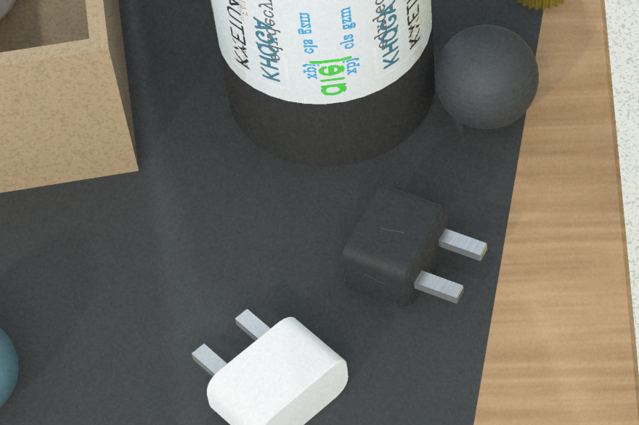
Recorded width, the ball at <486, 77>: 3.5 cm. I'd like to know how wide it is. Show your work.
Real size = 3.5 cm (from the question)
So the width is 3.5 cm.
